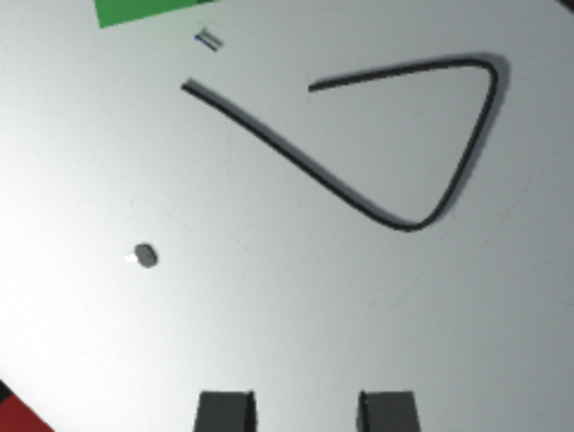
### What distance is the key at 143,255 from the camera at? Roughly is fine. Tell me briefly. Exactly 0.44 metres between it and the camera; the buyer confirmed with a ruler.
Measured from the camera, the key at 143,255 is 0.44 metres away.

